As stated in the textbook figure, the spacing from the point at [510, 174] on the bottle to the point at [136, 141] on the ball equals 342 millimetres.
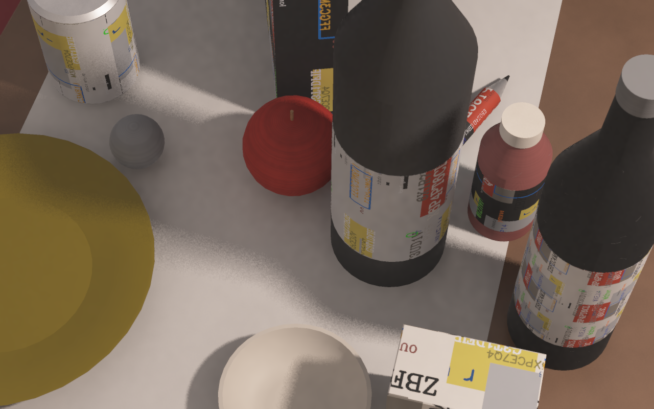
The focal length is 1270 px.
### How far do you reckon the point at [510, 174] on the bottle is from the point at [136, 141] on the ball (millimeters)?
342

